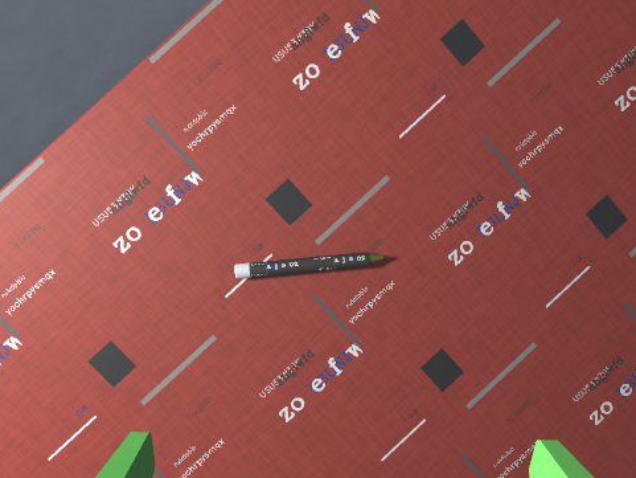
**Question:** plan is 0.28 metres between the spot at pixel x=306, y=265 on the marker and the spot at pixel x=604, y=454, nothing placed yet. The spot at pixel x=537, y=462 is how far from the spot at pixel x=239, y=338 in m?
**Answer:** 0.321 metres

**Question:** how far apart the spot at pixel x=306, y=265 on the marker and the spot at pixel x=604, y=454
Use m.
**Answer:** 0.346 metres

